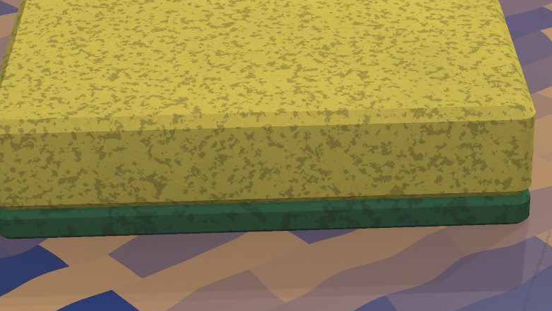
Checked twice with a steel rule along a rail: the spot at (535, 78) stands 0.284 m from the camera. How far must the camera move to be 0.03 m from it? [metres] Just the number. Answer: 0.254
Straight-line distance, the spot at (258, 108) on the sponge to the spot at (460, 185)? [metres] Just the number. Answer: 0.032
